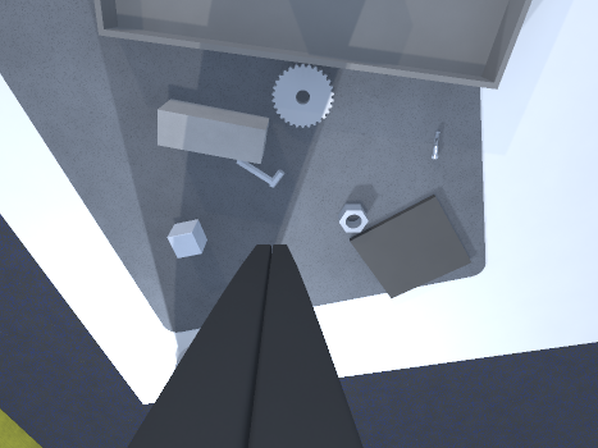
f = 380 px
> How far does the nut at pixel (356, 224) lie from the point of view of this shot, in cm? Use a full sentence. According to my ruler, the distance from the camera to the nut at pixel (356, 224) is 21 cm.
The nut at pixel (356, 224) is at a depth of 21 cm.
